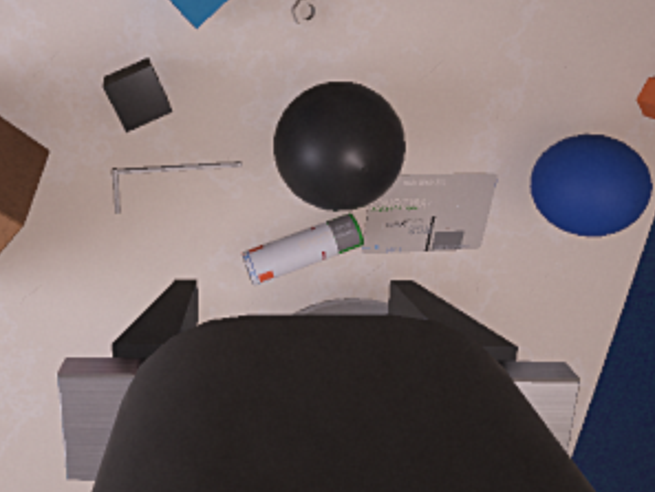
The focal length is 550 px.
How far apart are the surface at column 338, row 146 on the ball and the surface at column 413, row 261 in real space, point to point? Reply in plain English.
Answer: Between the surface at column 338, row 146 on the ball and the surface at column 413, row 261, the distance is 149 millimetres.
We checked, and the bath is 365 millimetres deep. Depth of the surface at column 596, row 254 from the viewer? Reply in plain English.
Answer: The distance between the lens and the surface at column 596, row 254 is 434 millimetres.
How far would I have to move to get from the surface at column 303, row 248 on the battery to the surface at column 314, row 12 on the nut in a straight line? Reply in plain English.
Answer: The 3D distance between the surface at column 303, row 248 on the battery and the surface at column 314, row 12 on the nut comes to 131 millimetres.
